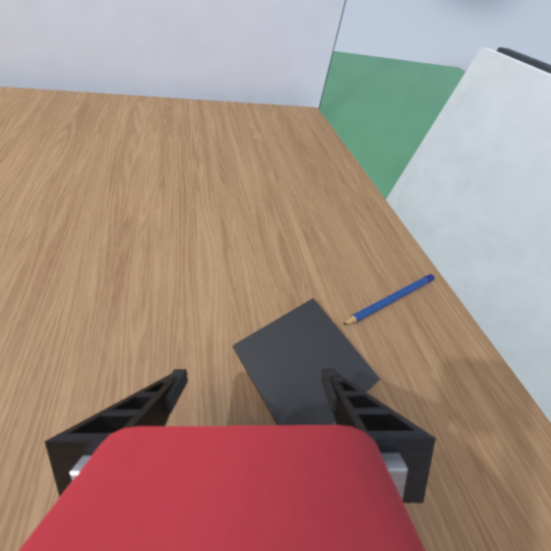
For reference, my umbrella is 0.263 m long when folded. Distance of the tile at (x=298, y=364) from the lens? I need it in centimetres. 17.3 centimetres.
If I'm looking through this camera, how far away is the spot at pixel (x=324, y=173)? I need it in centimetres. 34.2 centimetres.
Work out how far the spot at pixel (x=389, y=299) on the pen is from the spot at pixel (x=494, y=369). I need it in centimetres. 10.2 centimetres.
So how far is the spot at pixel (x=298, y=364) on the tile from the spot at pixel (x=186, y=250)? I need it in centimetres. 14.9 centimetres.
